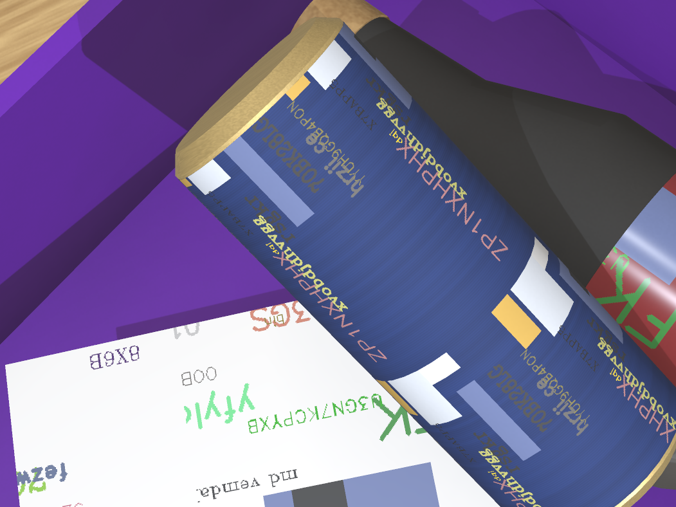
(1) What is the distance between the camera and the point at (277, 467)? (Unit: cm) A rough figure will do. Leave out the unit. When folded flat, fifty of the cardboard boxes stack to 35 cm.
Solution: 35
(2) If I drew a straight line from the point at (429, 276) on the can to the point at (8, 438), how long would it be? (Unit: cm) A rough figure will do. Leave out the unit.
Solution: 20
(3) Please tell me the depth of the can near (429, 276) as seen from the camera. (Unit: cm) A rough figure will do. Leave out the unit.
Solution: 28
